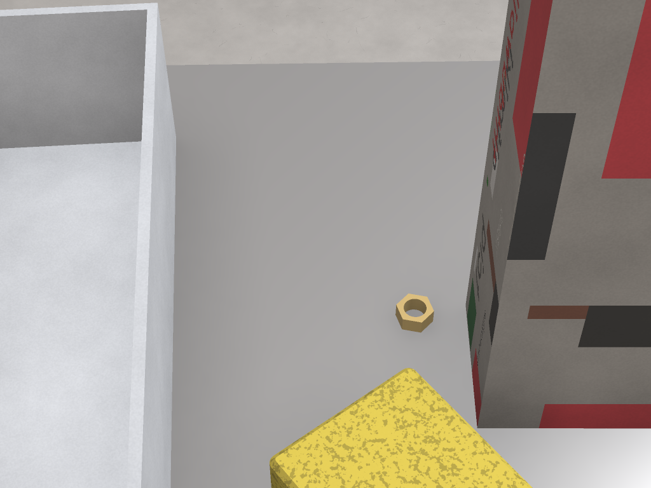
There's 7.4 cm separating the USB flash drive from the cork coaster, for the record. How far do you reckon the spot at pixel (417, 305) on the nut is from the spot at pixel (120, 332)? 11.5 cm
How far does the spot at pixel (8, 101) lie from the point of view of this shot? 50.1 cm
